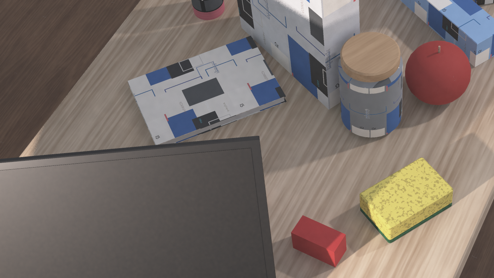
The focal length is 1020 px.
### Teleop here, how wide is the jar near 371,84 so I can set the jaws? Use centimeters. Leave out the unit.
7.2

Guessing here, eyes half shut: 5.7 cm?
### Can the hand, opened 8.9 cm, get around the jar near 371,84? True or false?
True.

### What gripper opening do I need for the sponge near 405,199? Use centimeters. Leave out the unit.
6.4

